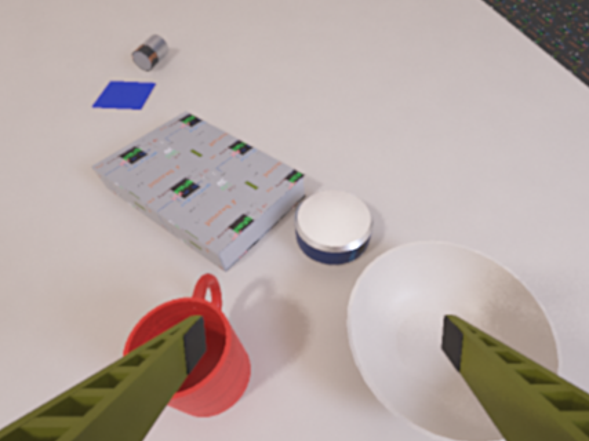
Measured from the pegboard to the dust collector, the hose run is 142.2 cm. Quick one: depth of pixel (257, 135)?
49.3 cm

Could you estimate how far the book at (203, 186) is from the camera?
38.1 cm

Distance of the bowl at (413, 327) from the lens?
29 cm

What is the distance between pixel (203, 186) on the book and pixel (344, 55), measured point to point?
42.2 cm

